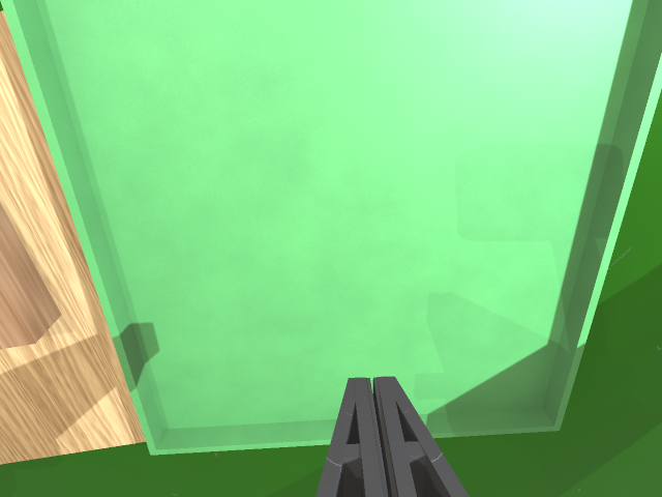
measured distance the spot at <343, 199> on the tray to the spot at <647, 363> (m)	0.238
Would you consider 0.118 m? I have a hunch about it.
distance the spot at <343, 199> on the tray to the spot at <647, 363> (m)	0.238
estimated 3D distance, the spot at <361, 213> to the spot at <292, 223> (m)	0.036
